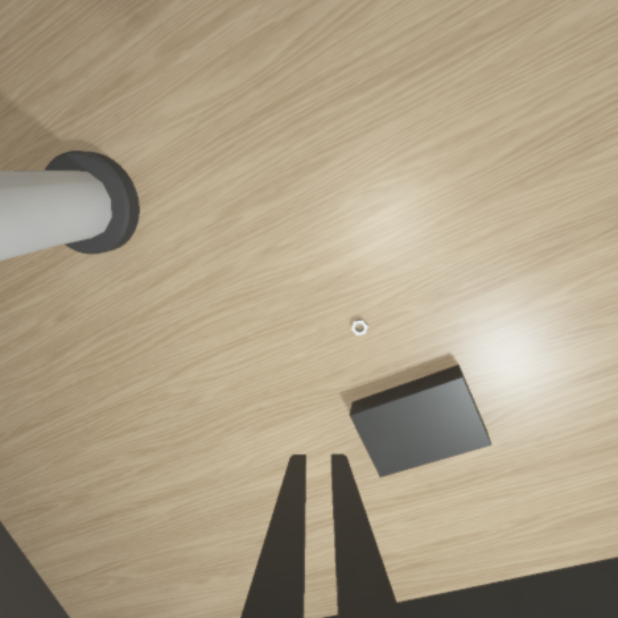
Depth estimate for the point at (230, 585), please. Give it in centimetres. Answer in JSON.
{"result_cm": 53.4}
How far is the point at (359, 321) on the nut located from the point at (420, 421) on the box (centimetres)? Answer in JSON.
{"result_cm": 10.3}
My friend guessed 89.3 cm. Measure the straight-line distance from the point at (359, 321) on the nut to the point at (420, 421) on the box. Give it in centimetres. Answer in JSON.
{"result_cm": 10.3}
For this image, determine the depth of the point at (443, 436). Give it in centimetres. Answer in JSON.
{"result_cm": 40.3}
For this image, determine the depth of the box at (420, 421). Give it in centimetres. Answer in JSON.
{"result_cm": 40.3}
